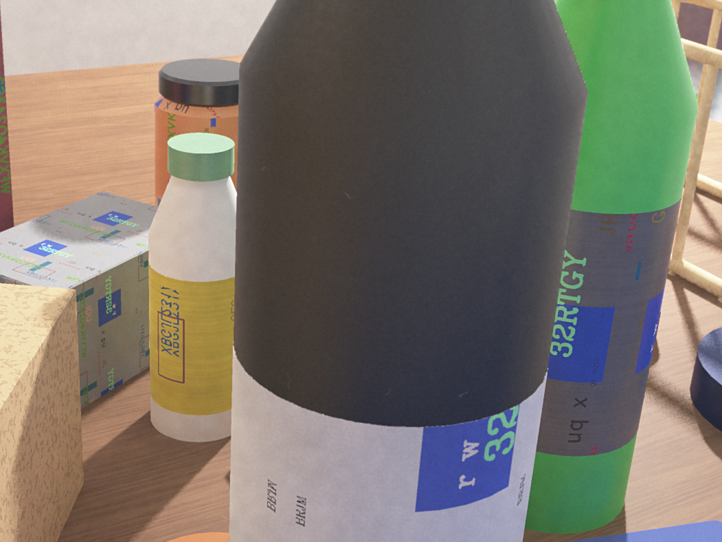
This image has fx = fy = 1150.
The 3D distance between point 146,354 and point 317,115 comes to 37.6 cm.
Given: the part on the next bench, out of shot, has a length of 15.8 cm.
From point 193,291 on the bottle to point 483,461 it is 25.2 cm.
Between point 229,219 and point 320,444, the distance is 24.4 cm.
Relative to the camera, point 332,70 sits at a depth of 25.9 cm.
